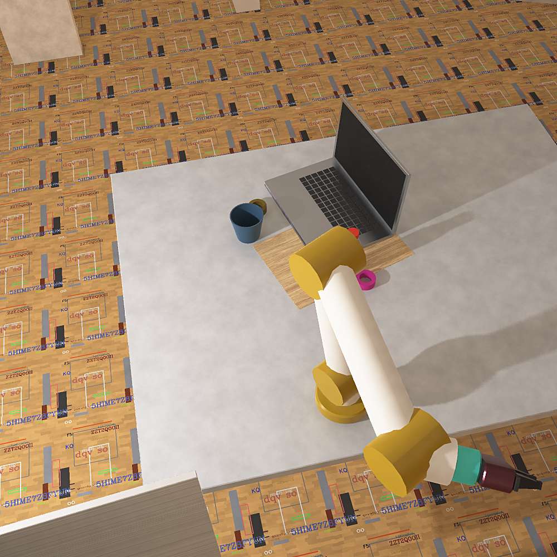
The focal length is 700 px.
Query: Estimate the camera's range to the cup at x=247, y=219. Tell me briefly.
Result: Depth: 1.87 meters.
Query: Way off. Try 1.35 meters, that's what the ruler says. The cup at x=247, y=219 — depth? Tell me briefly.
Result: The camera is 1.35 meters from the cup at x=247, y=219.
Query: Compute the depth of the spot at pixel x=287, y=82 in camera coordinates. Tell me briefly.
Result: It's 2.38 meters away.
